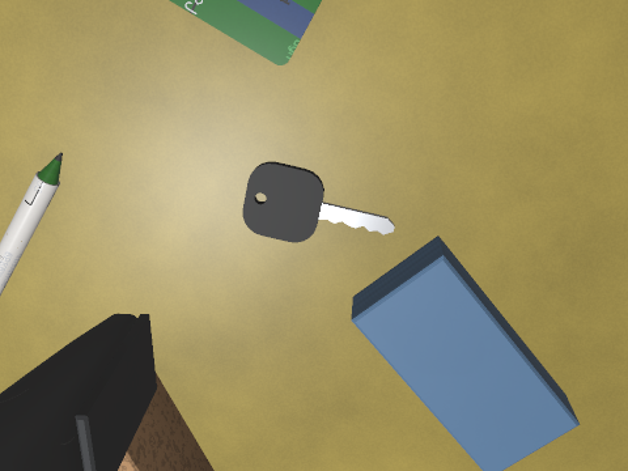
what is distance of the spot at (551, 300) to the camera 9.3 inches
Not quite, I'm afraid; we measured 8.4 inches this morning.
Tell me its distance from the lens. 8.4 inches
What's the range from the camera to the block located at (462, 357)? 7.9 inches
